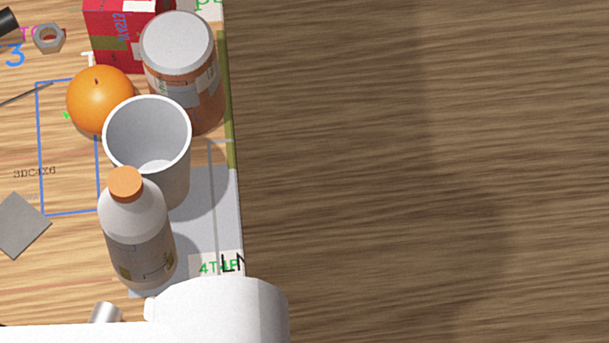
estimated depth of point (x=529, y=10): 3.84 m
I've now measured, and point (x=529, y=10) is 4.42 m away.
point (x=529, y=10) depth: 4.42 m
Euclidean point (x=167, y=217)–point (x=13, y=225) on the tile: 0.2 m
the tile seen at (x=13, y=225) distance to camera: 3.39 m
